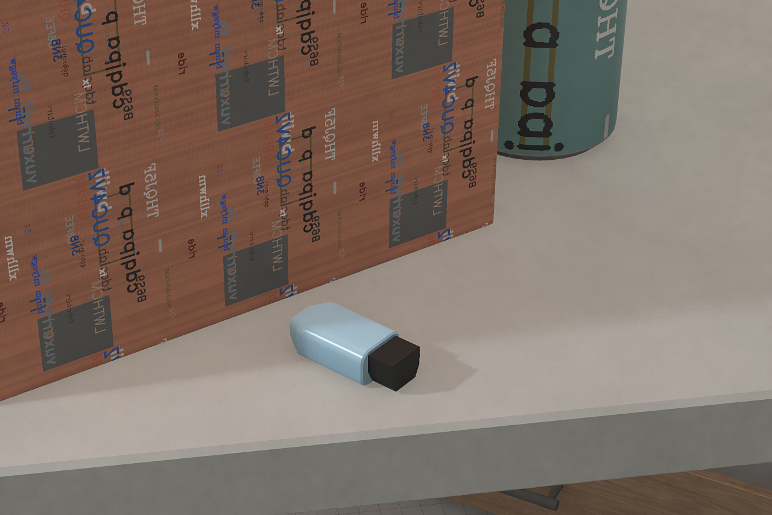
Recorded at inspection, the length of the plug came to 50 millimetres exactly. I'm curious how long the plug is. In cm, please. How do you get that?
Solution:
Physical size ≈ 5.0 cm, as given
No estimate is needed, so the answer is 5.0 cm.
